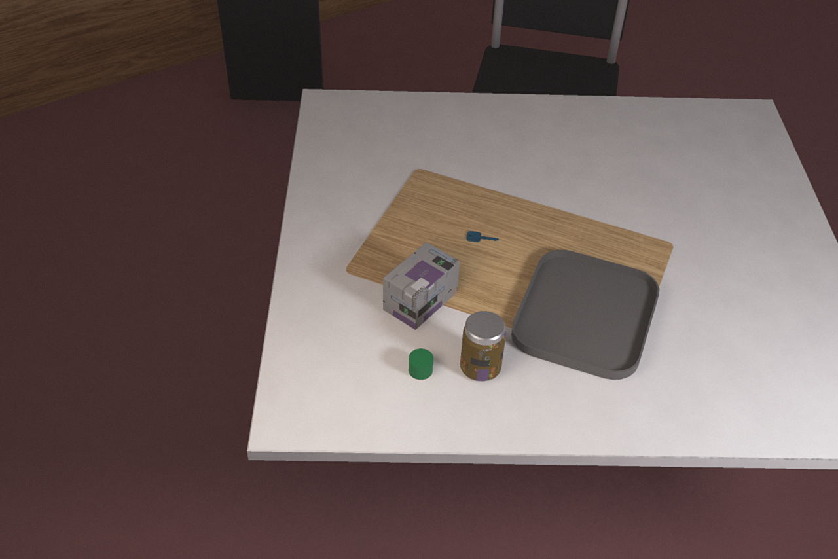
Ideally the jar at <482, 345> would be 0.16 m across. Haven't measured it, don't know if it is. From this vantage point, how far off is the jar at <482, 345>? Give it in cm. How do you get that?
Actual span ≈ 6.5 cm
Opposite edges: (461, 344), (503, 348)
Span in the image = √((503 - 461)² + (348 - 344)²) = 42 px
Focal length ≈ 940 px
Depth = focal length × actual span / span in the image = 940 × 6.5 / 42 = 145.5 cm
